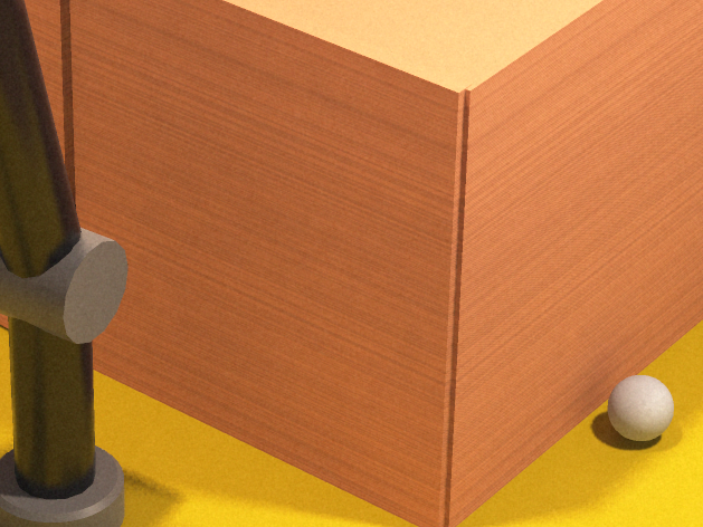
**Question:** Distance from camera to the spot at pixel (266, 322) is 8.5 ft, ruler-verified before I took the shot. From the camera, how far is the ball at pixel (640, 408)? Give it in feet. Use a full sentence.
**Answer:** In camera coordinates, the ball at pixel (640, 408) has a depth of 8.7 ft.

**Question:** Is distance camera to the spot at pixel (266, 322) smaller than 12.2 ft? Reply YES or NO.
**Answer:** YES.

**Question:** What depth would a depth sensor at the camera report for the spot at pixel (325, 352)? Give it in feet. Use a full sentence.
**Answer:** The distance from the camera to the spot at pixel (325, 352) is 8.4 ft.

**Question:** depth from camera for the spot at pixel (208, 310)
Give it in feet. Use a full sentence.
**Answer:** Along the camera's viewing axis, the spot at pixel (208, 310) is 8.6 ft out.

